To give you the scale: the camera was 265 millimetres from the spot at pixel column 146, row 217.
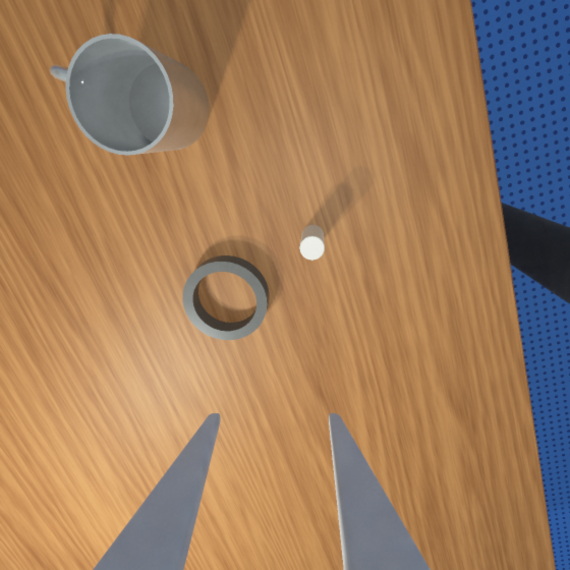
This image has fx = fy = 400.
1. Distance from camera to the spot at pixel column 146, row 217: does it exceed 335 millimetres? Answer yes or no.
no
